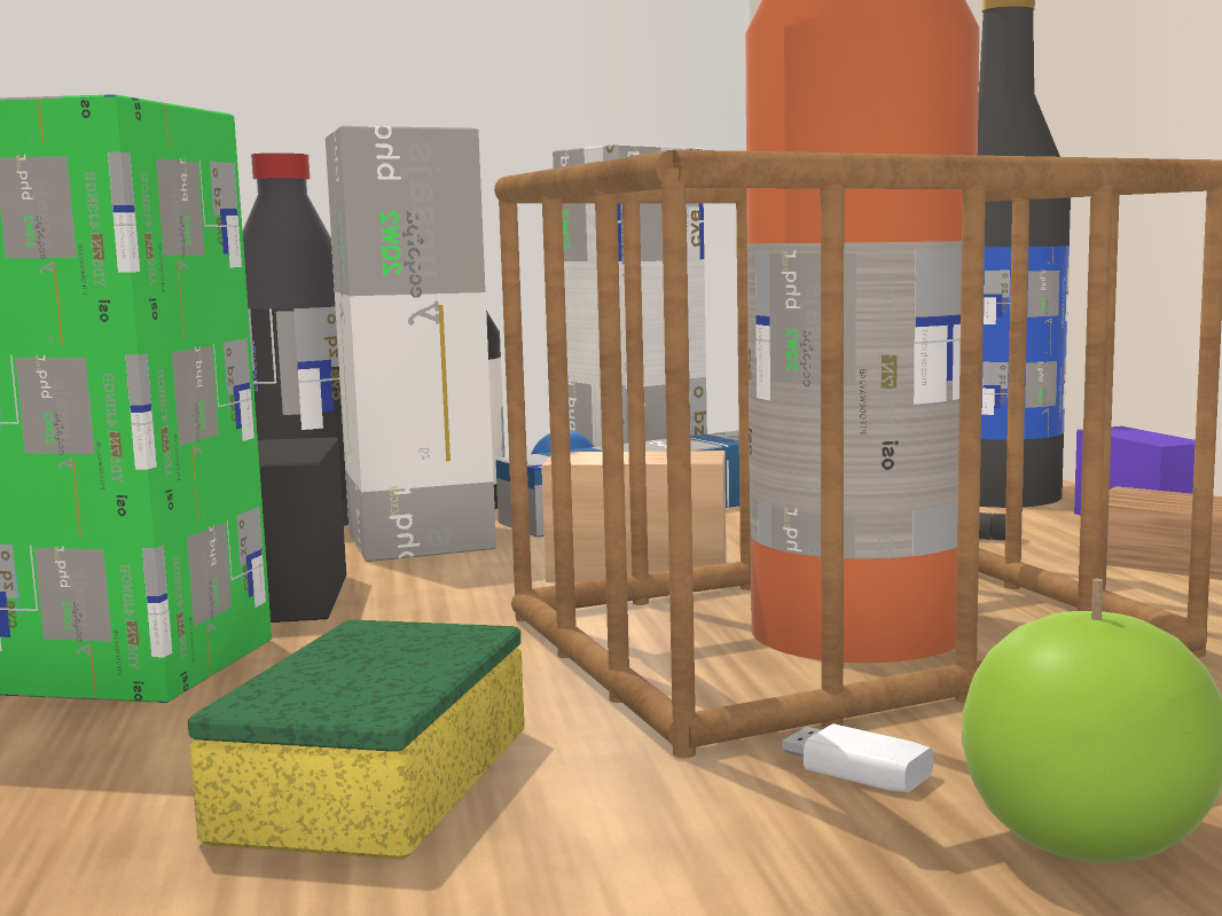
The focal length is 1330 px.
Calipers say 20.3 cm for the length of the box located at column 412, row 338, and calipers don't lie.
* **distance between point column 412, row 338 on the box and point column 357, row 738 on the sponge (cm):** 33.5
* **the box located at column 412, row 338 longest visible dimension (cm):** 20.3
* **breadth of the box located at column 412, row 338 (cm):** 7.1
